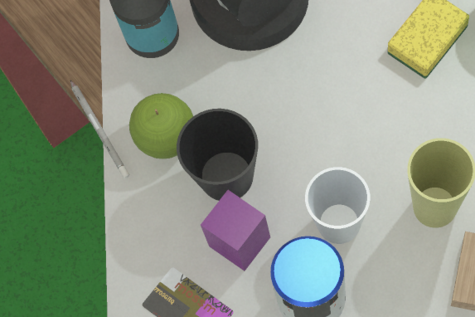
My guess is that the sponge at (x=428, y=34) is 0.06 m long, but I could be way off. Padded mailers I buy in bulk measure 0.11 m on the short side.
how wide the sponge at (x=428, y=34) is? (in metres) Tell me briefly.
Somewhere near 0.06 m.
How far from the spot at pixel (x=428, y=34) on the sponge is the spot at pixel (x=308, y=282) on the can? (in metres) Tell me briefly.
0.35 m or so.
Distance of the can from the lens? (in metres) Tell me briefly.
Maybe 1.21 m.
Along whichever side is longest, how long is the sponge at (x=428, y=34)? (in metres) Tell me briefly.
About 0.09 m.
